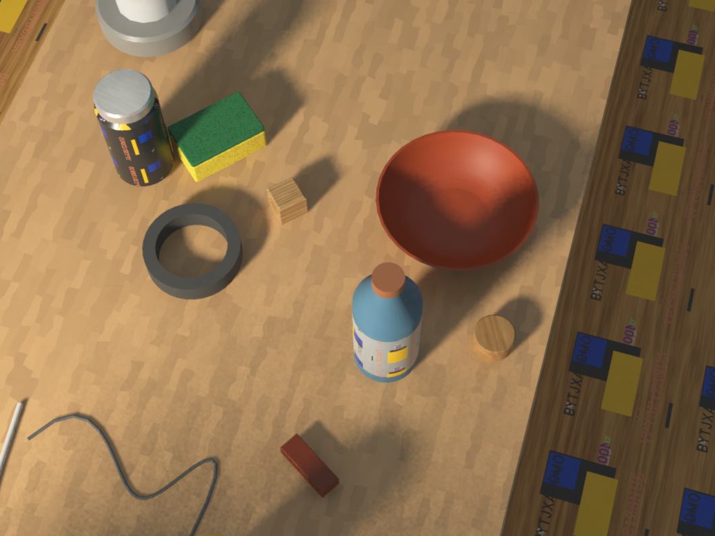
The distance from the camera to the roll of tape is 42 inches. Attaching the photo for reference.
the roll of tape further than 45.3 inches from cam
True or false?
False.

